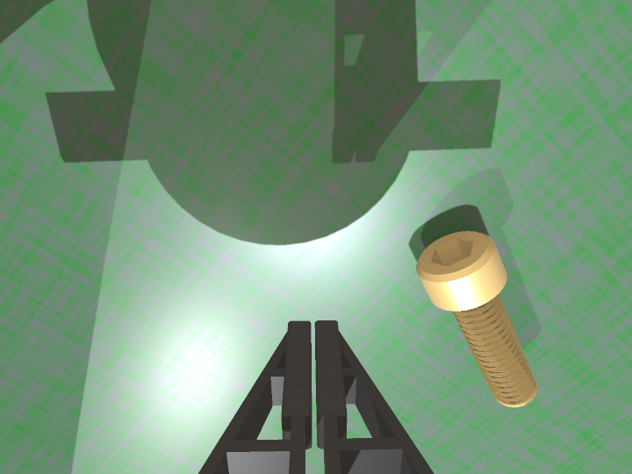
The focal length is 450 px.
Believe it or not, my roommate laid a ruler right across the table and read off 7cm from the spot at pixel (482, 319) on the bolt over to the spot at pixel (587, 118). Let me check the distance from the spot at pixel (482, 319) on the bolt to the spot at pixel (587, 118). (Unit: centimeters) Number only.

7

